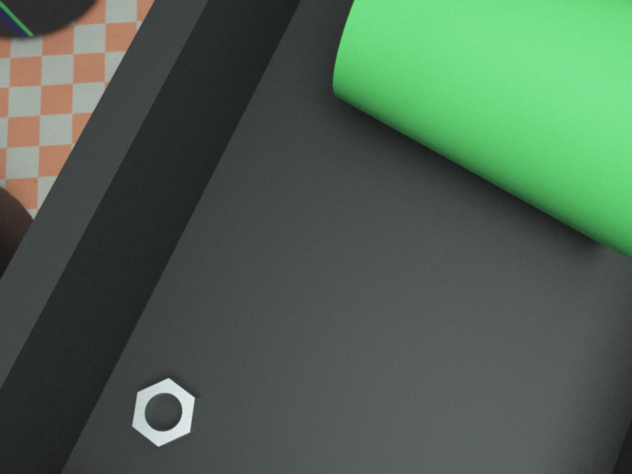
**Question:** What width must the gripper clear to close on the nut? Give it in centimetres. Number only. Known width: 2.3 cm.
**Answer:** 2.3

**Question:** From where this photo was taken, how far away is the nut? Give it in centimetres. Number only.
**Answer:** 24.2

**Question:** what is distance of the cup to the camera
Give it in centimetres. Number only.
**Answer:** 20.1

